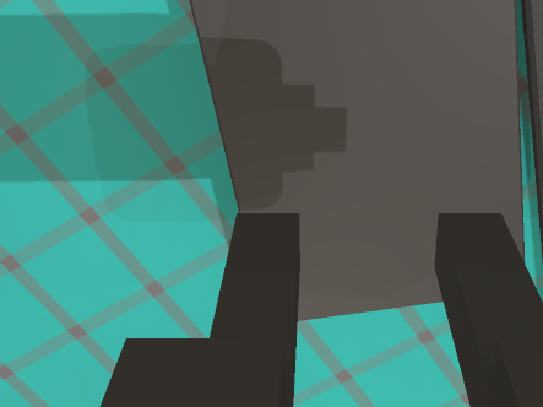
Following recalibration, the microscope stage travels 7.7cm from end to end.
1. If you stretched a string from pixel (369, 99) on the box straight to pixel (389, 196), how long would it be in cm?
Approx. 3.3cm.
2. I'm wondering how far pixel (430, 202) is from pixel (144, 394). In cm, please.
Approx. 14.6cm.
